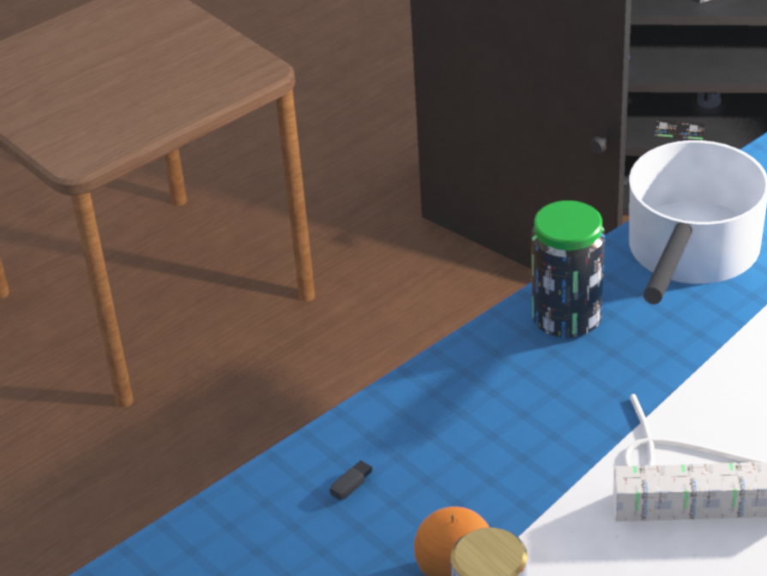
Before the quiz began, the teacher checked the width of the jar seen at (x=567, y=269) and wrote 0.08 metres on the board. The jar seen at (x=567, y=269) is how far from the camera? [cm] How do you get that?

Actual span ≈ 8.0 cm (as stated)
Endpoints: (532, 269), (602, 269)
Span in pixels = 602 - 532 = 70 px
Focal length ≈ 1770 px
Depth = focal length * actual span / span in pixels = 1770 * 8.0 / 70 = 202.3 cm
